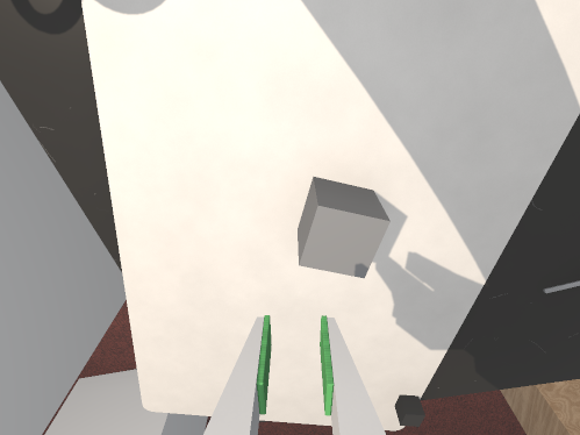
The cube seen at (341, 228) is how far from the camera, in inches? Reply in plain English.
Along the camera's viewing axis, the cube seen at (341, 228) is 8.6 in out.
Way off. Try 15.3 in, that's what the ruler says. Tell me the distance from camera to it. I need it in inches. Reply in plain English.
The depth at the cube seen at (341, 228) is 15.3 in.
